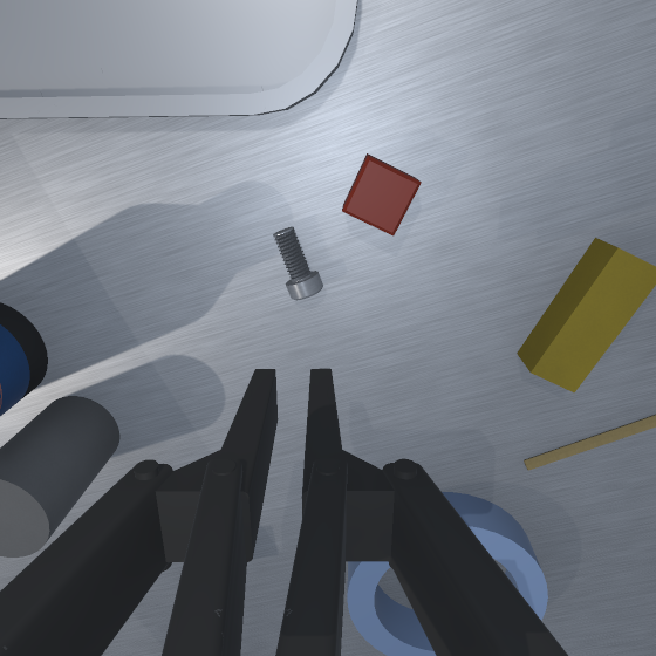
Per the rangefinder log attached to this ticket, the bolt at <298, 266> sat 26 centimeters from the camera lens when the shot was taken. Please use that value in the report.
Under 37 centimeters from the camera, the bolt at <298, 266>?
Yes
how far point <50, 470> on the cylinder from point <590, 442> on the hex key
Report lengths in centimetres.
31
